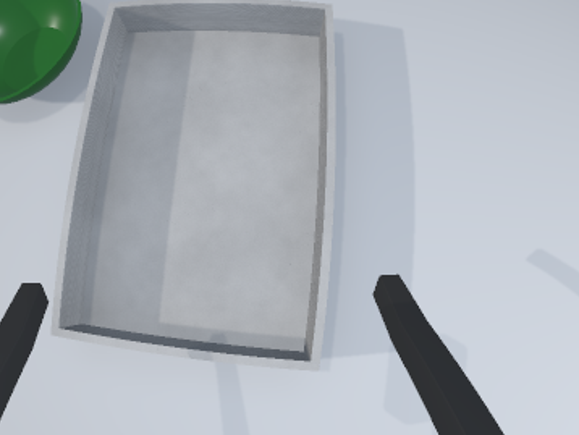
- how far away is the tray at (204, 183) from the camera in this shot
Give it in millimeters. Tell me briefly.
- 273 mm.
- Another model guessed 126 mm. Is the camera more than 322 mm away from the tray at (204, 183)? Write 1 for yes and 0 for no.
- 0
